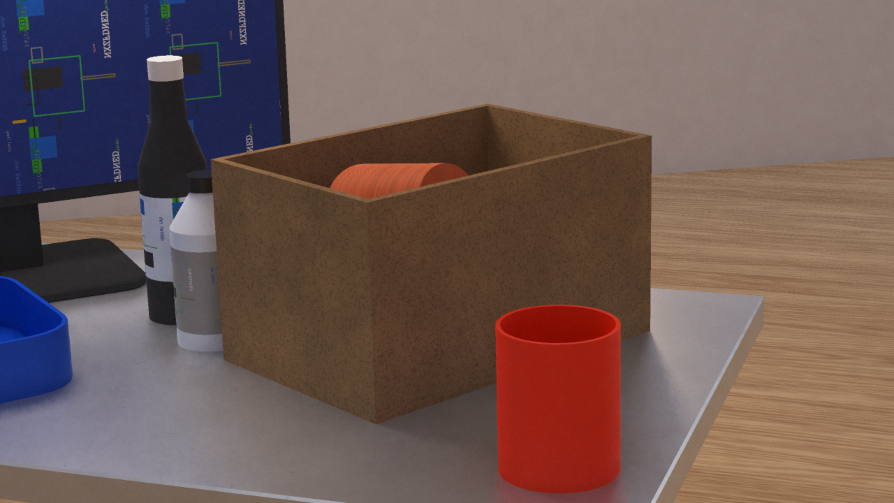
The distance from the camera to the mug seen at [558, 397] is 114 cm.
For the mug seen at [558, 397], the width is 8 cm.
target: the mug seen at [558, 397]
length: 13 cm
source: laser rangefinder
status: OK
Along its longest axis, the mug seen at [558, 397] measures 13 cm.
